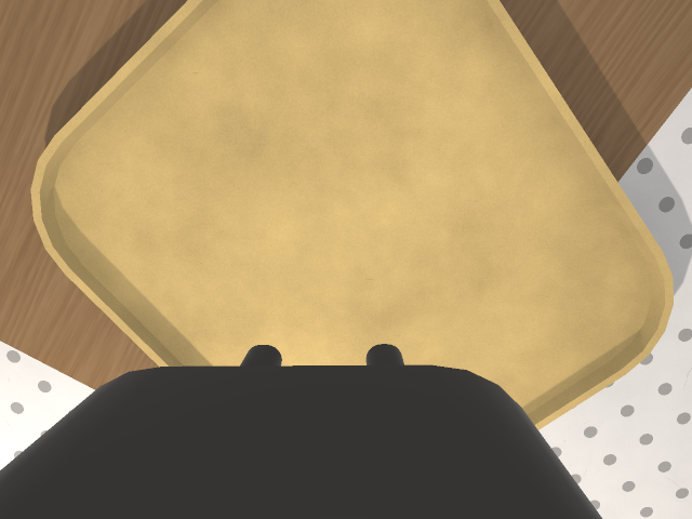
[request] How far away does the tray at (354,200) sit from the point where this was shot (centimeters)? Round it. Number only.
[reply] 20
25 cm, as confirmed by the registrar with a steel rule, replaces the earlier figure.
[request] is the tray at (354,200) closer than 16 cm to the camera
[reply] No.
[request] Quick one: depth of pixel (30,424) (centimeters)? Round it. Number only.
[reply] 30
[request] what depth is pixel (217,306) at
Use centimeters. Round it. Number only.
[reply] 27
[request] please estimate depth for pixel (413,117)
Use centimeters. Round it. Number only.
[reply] 24
